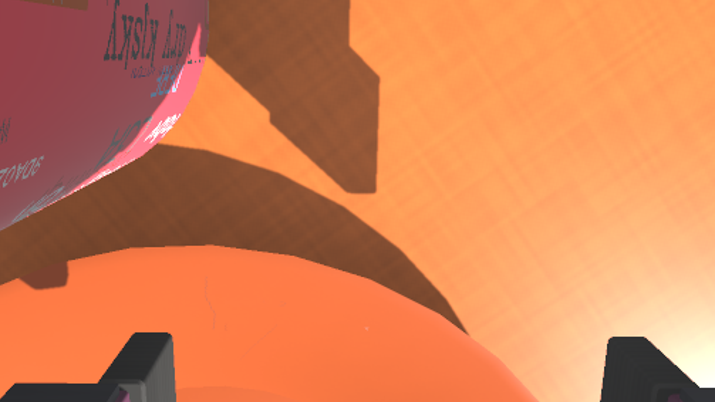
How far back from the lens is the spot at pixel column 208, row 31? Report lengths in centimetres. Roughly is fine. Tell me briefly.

The camera sees the spot at pixel column 208, row 31 at a depth of 14 centimeters.

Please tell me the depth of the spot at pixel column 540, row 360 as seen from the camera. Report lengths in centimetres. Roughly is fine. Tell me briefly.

Measured from the camera, the spot at pixel column 540, row 360 is 16 centimeters away.

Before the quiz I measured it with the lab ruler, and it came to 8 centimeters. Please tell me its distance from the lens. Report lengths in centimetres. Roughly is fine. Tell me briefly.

The distance from the camera to the spot at pixel column 540, row 360 is 8 centimeters.

